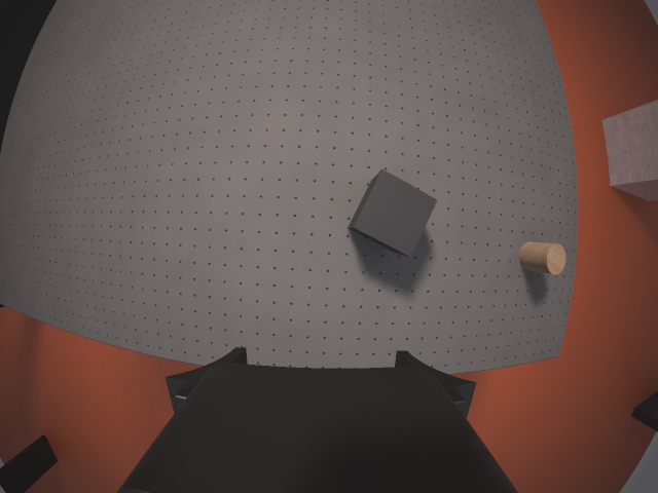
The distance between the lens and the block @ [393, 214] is 0.21 m.
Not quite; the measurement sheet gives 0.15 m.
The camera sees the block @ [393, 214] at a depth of 0.15 m.
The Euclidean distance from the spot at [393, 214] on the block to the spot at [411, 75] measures 0.12 m.
